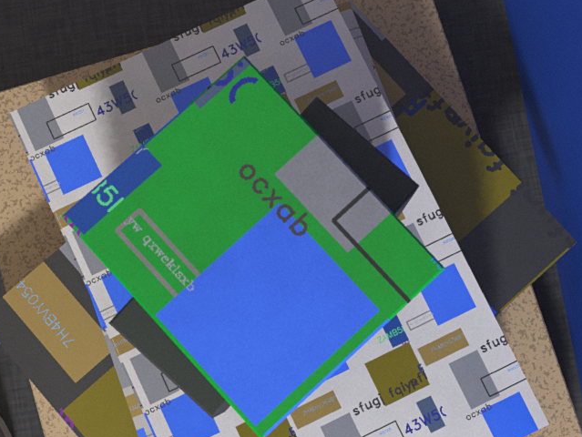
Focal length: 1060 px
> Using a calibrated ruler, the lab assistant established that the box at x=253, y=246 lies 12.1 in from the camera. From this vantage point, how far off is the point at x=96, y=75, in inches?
The camera is 16.3 in from the point at x=96, y=75.
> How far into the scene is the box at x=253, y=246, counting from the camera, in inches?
It's 12.1 in, as stated.
